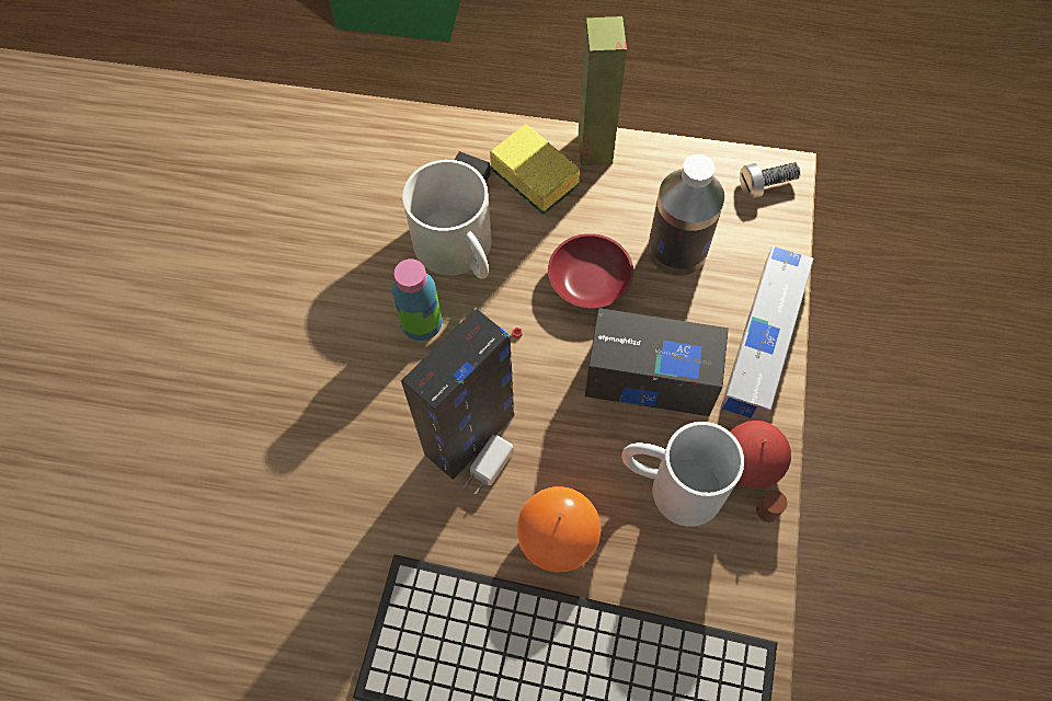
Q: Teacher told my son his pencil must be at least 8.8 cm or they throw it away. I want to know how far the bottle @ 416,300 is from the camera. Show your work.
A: True size ≈ 4.1 cm
Edge pixels: (396, 304), (436, 294)
Apparent size = √((436 − 396)² + (304 − 294)²) = 41 px
Focal length ≈ 950 px
Distance = focal length × true size / apparent size = 950 × 4.1 / 41 = 95.0 cm
